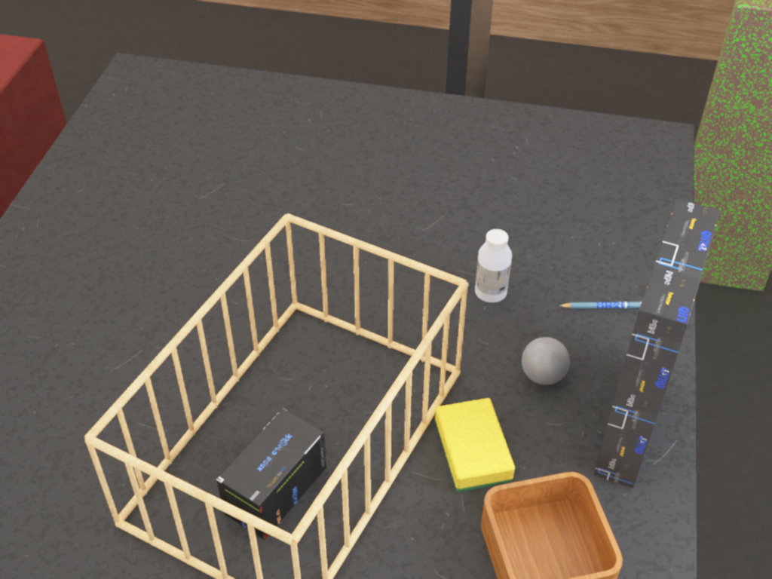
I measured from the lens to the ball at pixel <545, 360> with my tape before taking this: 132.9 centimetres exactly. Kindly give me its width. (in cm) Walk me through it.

Distance from the camera: about 132.9 cm (as stated)
Opposite edges: (522, 360), (569, 360)
Size in pixels = 569 - 522 = 47 px
Focal length: about 1010 px
Physical size = distance from the camera * size in pixels / focal length = 132.9 * 47 / 1010 = 6.2 cm
